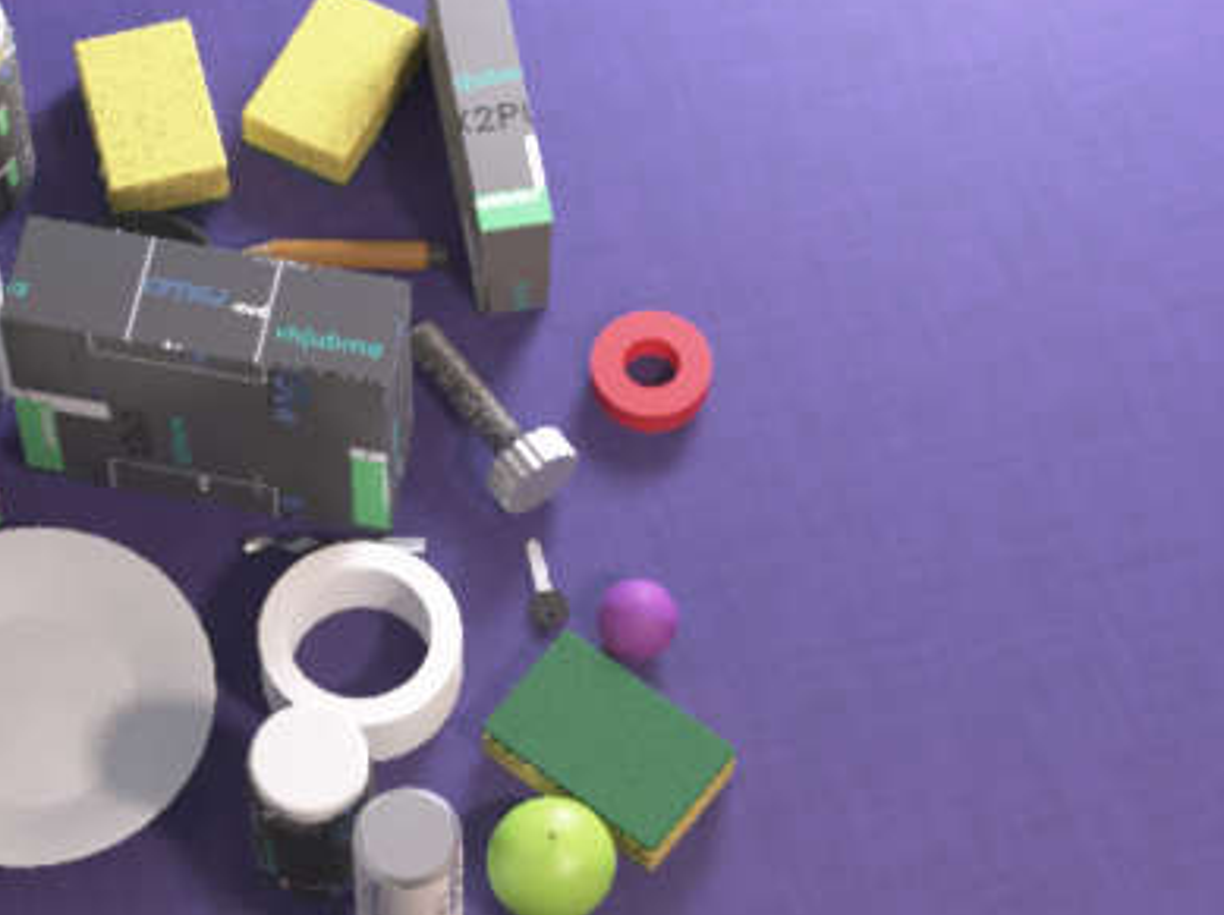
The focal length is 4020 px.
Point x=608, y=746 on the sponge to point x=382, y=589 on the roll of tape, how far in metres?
0.15

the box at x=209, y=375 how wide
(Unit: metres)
0.21

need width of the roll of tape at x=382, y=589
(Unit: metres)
0.1

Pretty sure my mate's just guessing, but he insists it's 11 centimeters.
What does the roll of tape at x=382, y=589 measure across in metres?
0.1

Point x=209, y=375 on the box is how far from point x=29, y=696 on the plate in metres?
0.21

